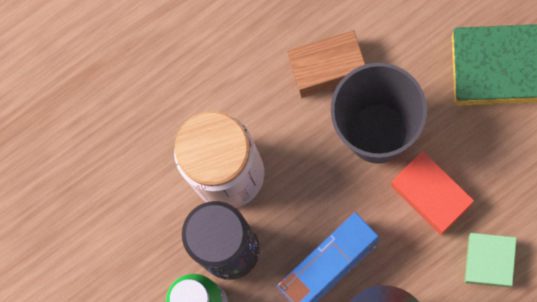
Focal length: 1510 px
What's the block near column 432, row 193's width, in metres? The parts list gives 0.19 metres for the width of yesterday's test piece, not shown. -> 0.04
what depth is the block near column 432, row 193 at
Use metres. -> 1.29
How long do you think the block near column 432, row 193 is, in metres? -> 0.06
